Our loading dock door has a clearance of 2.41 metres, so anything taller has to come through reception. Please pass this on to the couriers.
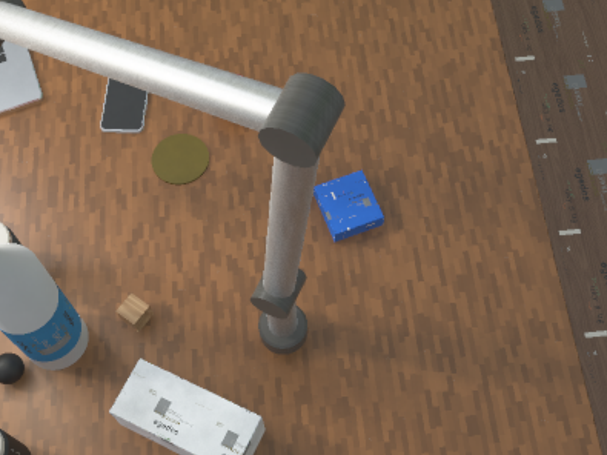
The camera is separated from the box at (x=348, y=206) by 1.281 metres.
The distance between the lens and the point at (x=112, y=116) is 1.379 metres.
